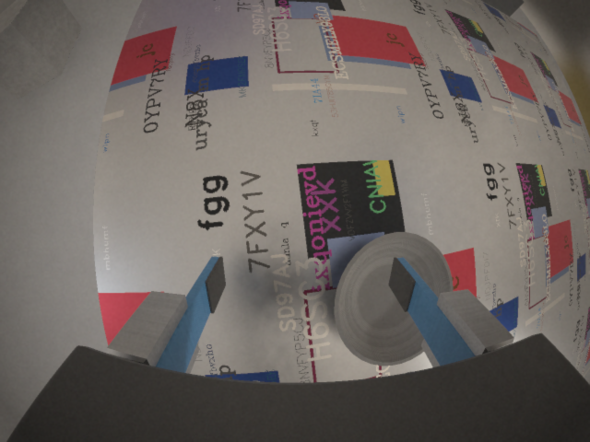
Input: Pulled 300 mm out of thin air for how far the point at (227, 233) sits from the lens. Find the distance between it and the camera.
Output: 176 mm
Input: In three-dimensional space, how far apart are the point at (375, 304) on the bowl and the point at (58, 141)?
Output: 1803 mm
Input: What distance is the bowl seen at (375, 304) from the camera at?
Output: 176 mm
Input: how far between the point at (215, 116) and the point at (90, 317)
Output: 1348 mm
